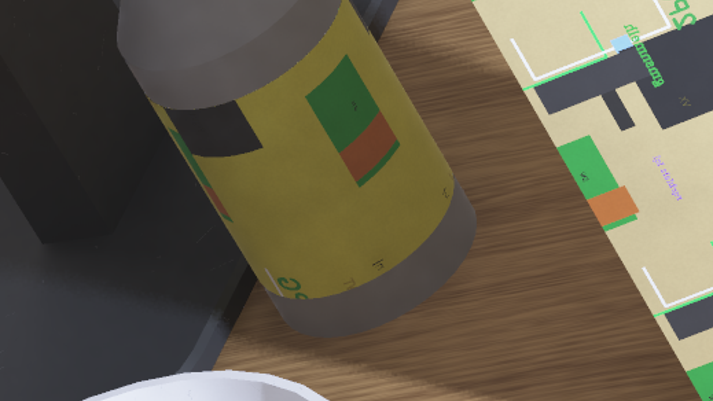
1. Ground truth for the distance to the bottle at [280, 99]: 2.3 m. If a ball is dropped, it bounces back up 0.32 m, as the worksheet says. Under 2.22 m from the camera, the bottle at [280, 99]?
No.
